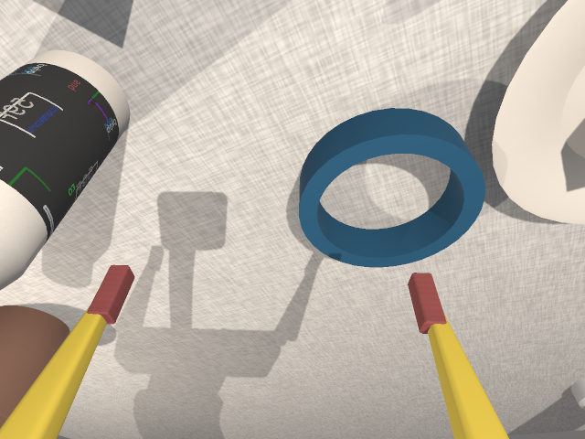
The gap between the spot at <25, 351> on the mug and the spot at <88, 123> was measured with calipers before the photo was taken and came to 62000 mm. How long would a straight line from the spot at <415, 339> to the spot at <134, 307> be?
267 mm.
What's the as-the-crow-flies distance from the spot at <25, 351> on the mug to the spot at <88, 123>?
62000 mm can't be right. It looks like about 263 mm.
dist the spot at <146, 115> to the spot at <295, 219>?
105 mm.
